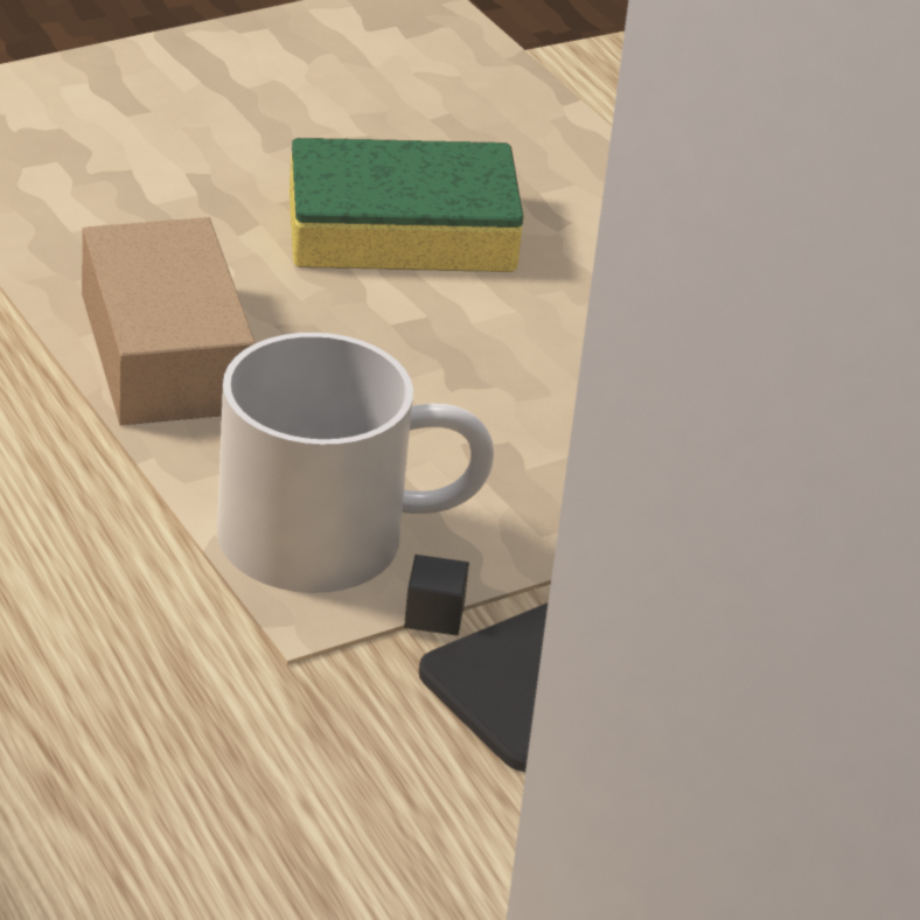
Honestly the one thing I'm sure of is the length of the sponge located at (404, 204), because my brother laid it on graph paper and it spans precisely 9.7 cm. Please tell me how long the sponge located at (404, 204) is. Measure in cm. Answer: 9.7 cm
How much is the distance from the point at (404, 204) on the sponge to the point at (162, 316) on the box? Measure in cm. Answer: 13.9 cm
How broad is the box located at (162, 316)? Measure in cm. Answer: 5.9 cm
